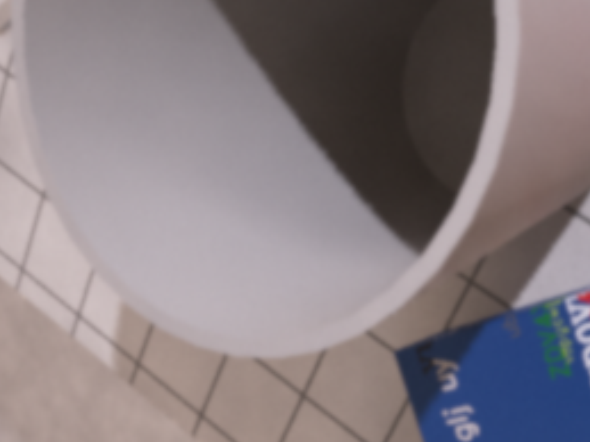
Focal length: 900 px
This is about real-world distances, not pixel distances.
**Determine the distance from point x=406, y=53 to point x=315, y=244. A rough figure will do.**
Approximately 3 inches

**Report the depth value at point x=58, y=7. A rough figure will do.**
Approximately 7 inches

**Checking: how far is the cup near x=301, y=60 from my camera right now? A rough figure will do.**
Approximately 8 inches

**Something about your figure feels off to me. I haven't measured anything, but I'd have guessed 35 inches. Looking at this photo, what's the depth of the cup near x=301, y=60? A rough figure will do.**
Approximately 8 inches

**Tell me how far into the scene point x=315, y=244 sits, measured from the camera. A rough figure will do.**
Approximately 7 inches

